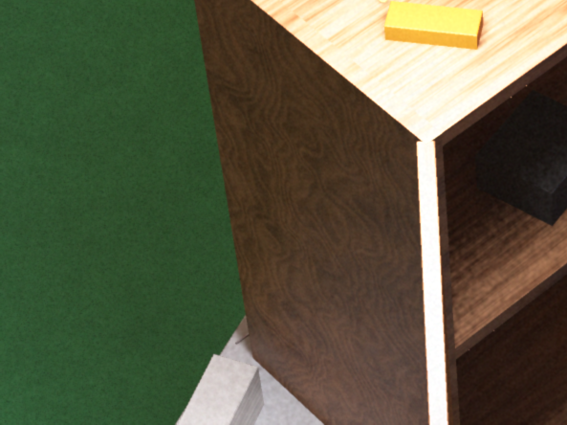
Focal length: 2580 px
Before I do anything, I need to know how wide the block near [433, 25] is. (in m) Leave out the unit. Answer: 0.03
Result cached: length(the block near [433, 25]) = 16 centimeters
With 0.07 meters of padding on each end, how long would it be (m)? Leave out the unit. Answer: 0.3
